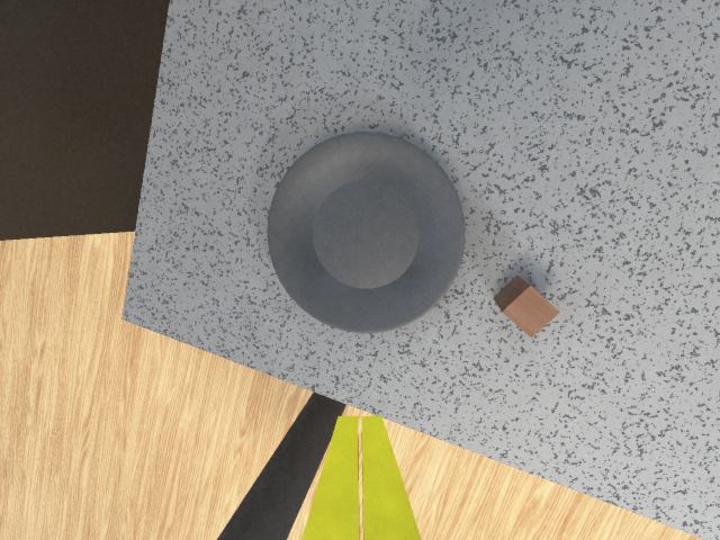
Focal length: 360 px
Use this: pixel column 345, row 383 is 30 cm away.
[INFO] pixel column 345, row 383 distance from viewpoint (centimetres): 30
